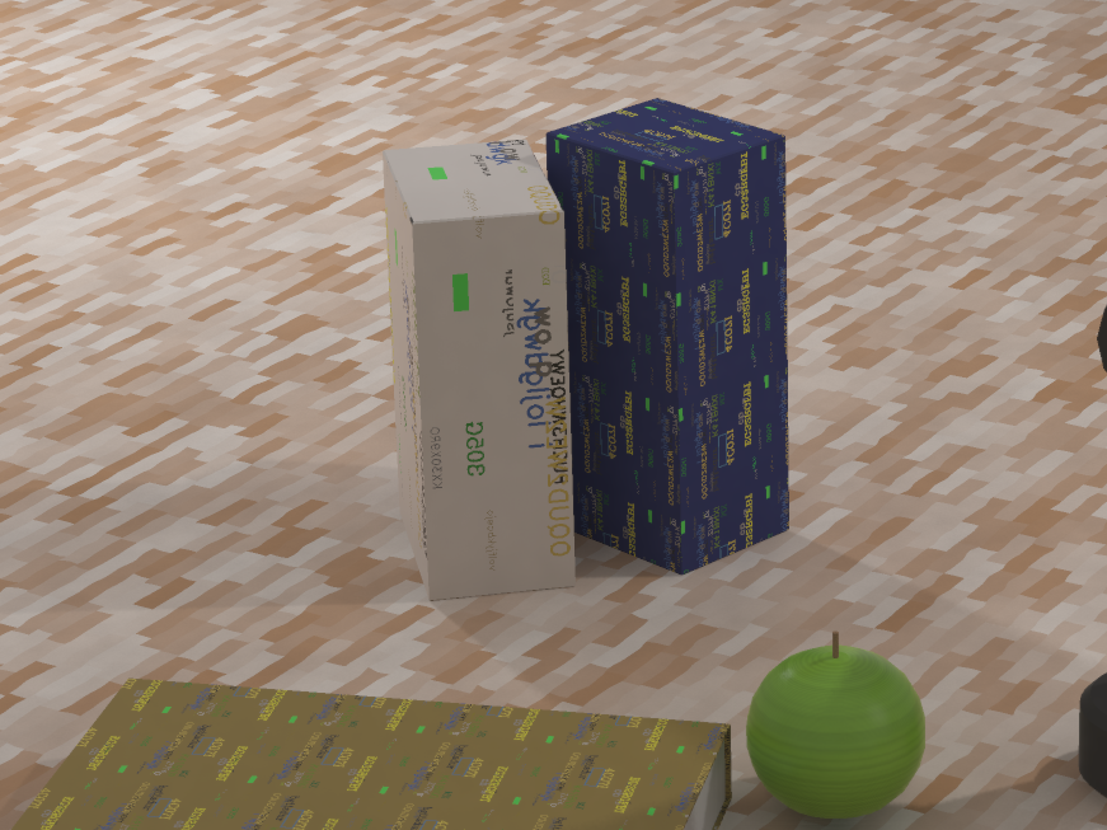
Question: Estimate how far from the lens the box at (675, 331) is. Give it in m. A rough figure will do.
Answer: 1.7

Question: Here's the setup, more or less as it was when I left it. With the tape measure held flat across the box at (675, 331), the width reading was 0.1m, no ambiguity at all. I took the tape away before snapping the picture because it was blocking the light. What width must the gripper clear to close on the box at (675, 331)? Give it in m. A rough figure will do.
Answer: 0.1

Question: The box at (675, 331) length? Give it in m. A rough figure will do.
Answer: 0.2

